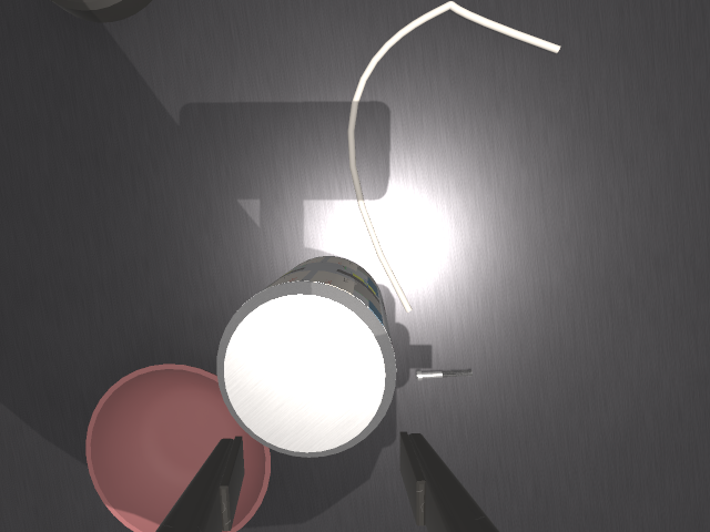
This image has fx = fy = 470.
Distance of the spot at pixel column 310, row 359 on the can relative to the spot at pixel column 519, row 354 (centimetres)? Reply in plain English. Straight-line distance, the spot at pixel column 310, row 359 on the can to the spot at pixel column 519, row 354: 17 cm.
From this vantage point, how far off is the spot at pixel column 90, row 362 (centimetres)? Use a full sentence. The camera is separated from the spot at pixel column 90, row 362 by 29 cm.
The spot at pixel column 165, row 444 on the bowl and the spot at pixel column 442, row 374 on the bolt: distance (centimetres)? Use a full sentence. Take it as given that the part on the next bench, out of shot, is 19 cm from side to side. The segment joining the spot at pixel column 165, row 444 on the bowl and the spot at pixel column 442, row 374 on the bolt has a length of 18 cm.
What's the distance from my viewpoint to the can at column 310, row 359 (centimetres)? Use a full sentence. The distance between the lens and the can at column 310, row 359 is 17 cm.
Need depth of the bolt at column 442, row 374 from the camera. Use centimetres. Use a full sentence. Along the camera's viewing axis, the bolt at column 442, row 374 is 29 cm out.
